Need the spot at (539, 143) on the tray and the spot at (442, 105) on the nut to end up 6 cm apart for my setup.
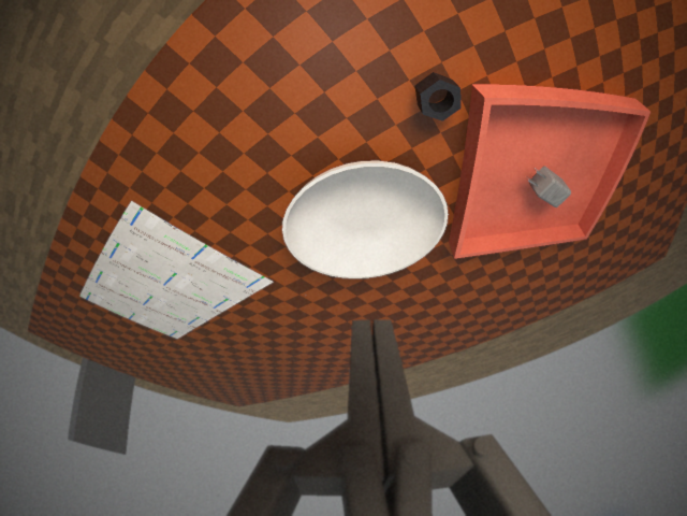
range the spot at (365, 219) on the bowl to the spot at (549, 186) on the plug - 20 cm.
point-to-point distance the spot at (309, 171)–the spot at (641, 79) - 36 cm.
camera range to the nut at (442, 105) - 23 cm.
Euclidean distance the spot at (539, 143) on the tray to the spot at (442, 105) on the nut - 12 cm.
